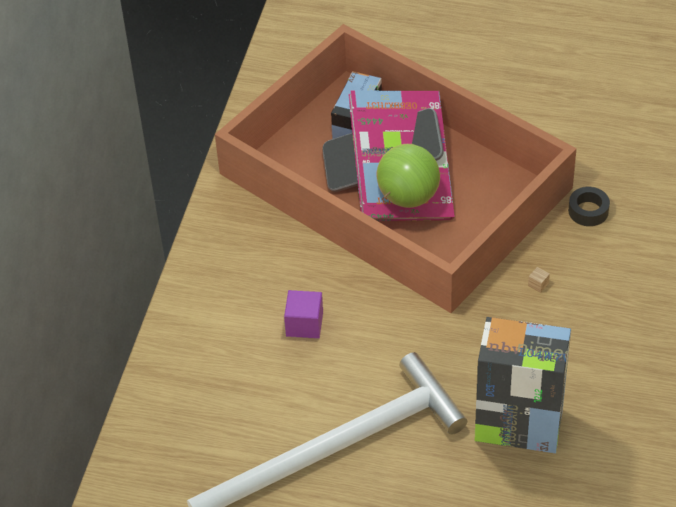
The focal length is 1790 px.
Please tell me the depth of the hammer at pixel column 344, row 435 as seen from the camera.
2.05m.
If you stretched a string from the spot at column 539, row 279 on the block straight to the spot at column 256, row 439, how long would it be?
0.4m.
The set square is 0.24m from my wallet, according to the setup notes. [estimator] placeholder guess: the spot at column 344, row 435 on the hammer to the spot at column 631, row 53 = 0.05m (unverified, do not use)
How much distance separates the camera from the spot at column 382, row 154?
2.27m.
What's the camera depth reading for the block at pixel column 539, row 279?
2.19m.
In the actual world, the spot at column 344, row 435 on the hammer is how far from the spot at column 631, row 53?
0.75m.
